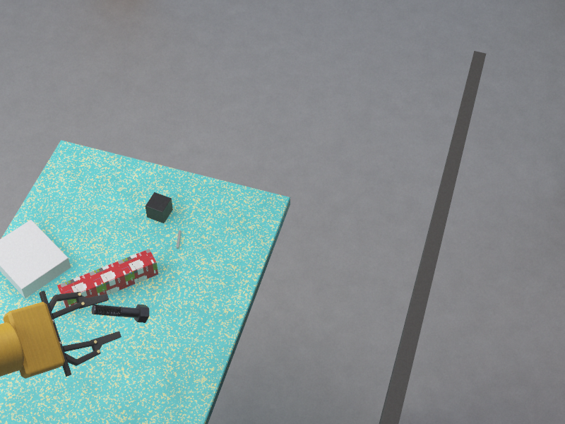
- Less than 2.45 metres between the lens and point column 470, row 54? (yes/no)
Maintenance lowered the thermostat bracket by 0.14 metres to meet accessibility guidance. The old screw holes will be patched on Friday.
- no
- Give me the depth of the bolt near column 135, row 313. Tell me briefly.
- About 1.4 metres.
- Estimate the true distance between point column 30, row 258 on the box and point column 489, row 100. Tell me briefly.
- Straight line: 2.15 metres.
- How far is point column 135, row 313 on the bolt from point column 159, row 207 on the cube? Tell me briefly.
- Around 0.47 metres.
